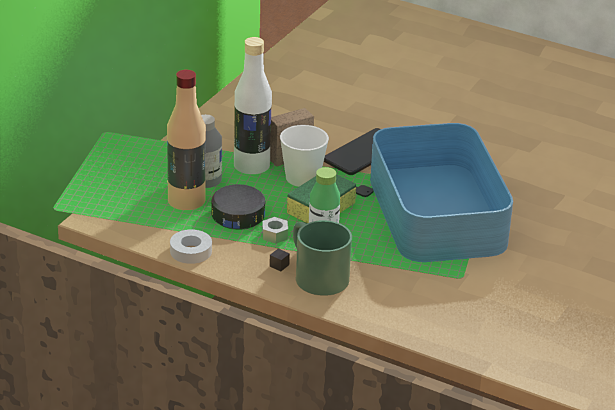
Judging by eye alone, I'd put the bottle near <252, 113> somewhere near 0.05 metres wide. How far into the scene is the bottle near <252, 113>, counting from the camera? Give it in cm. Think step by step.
Physical span ≈ 5.9 cm
Endpoints: (234, 105), (271, 106)
Span in the image = sqrt((271 - 234)^2 + (106 - 105)^2) = 37 px
Focal length ≈ 1740 px
Depth = focal length * physical span / span in the image = 1740 * 5.9 / 37 = 277.5 cm
